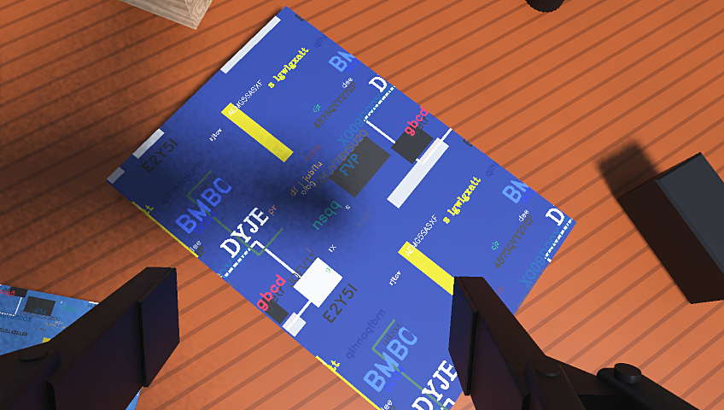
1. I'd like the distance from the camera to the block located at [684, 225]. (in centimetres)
25.3 cm
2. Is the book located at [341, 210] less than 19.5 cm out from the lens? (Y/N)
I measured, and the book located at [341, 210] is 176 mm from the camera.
Y
